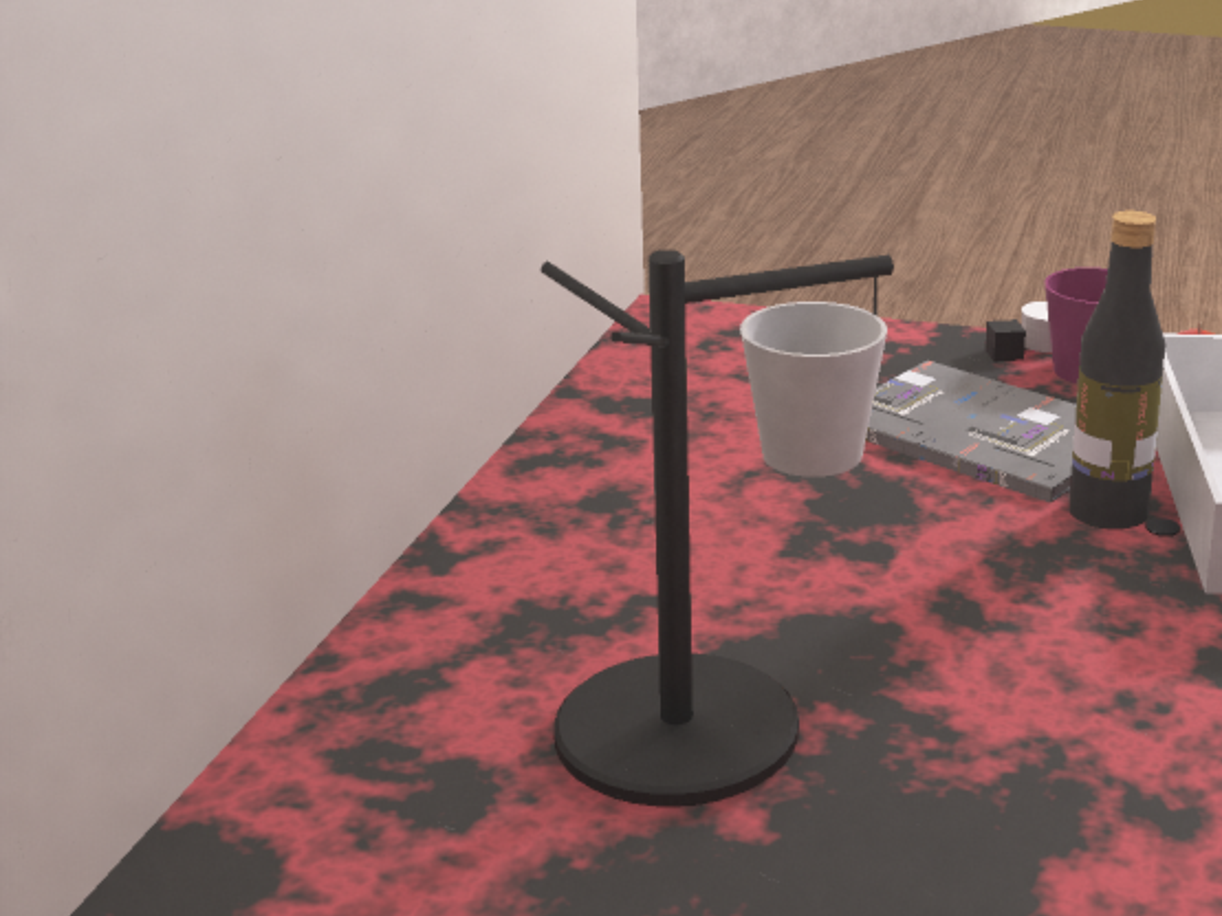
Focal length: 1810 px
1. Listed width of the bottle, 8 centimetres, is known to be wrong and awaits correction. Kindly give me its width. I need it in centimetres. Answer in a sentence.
The physical width of the bottle comes out to 6 centimetres.
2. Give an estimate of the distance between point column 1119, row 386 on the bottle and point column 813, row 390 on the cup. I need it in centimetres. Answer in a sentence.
The 3D distance between point column 1119, row 386 on the bottle and point column 813, row 390 on the cup comes to 37 centimetres.
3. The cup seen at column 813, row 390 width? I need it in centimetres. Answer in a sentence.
The cup seen at column 813, row 390 has a width of 7 centimetres.
